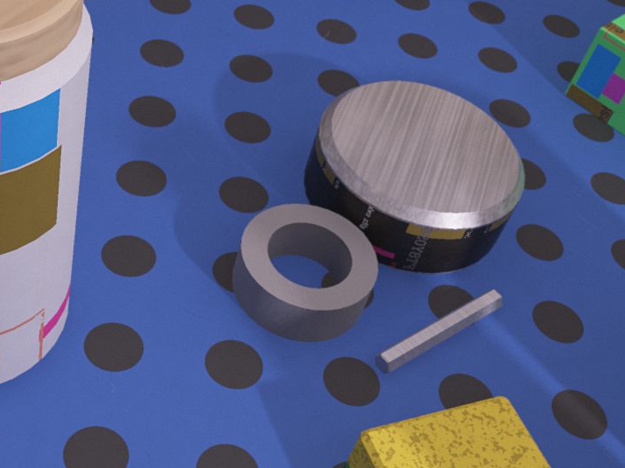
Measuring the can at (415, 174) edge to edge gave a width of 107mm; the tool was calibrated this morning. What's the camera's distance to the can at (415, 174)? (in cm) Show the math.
Real size = 10.7 cm (from the question)
Opposite edges: (319, 125), (503, 227)
Size in the image = √((503 − 319)² + (227 − 125)²) = 210 px
Focal length ≈ 980 px
Distance = focal length × real size / size in the image = 980 × 10.7 / 210 = 49.9 cm
